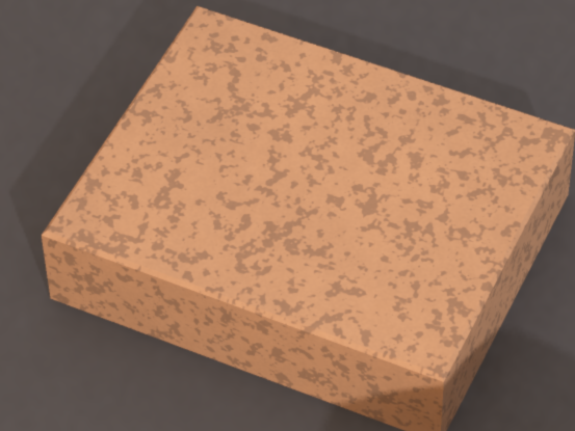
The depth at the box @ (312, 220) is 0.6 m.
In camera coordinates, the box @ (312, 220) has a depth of 0.6 m.
